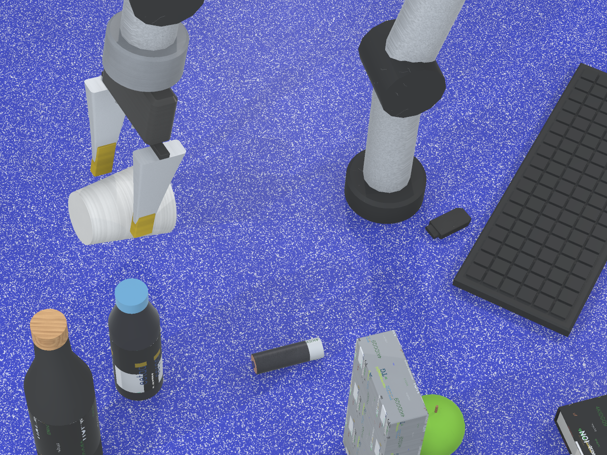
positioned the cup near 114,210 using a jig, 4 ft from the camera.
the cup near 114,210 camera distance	4 ft.
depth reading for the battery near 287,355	4 ft.
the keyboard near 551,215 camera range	4 ft.
